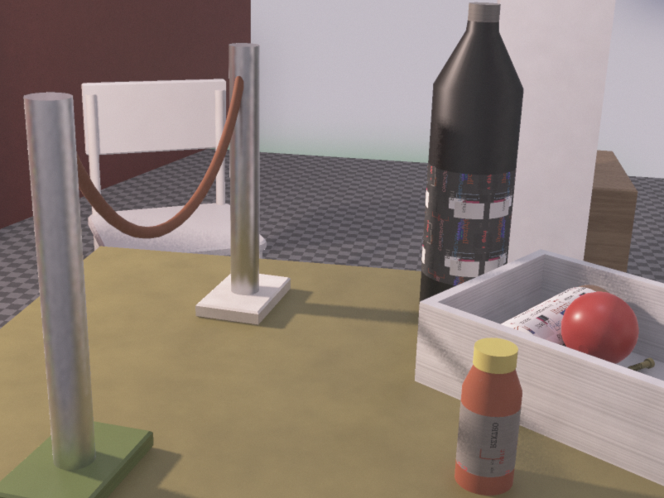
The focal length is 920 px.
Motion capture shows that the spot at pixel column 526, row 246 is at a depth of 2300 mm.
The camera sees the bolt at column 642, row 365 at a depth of 834 mm.
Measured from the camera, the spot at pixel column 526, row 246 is 2300 mm away.
